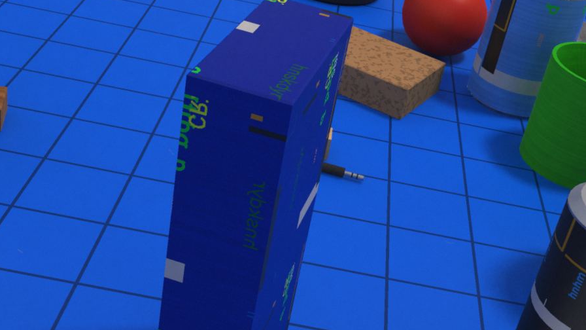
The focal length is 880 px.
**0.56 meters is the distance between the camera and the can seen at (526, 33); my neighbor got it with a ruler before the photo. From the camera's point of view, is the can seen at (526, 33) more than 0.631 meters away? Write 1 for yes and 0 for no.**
0

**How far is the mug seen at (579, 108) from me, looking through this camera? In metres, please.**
0.499

